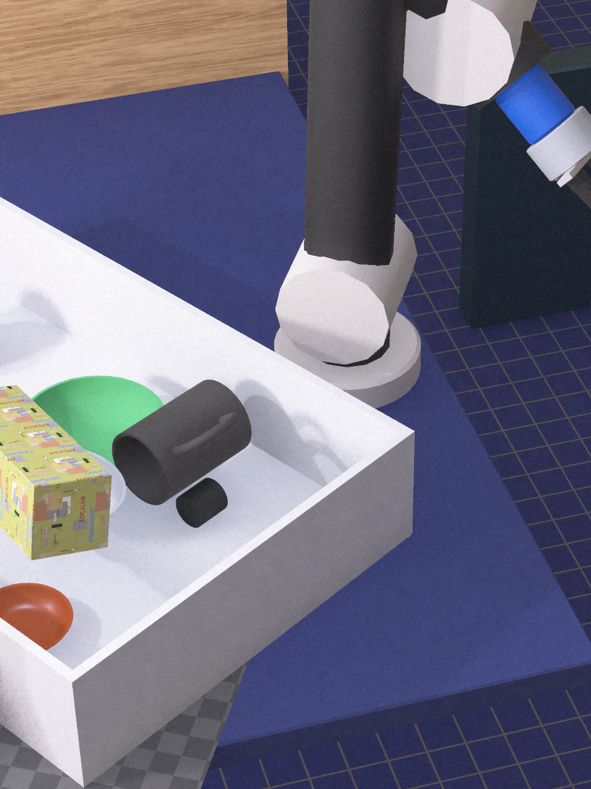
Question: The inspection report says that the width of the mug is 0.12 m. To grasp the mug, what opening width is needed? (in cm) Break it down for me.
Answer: Real span = 12.0 cm, as given
There's nothing to calculate: the width is 12.0 cm.
